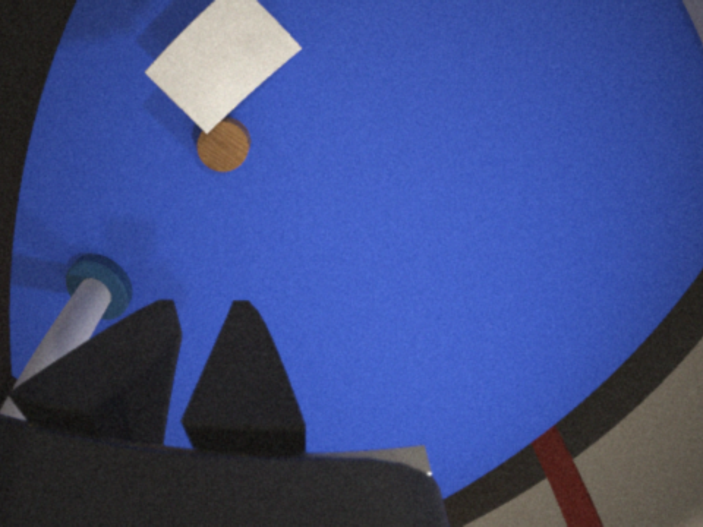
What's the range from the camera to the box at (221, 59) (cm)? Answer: Approximately 21.5 centimetres.
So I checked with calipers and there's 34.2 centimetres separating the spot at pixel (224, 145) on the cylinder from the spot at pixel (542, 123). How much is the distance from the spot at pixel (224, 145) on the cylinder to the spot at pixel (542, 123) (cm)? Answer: 34.2 centimetres.
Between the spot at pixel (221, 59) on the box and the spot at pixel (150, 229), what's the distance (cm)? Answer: Approximately 22.3 centimetres.
